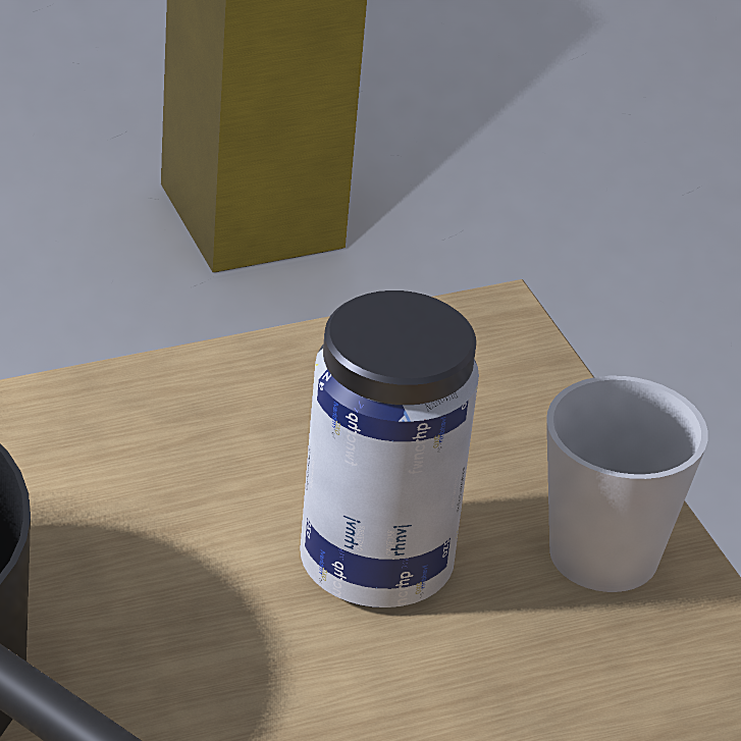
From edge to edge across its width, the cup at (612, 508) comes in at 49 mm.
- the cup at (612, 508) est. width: 49 mm.
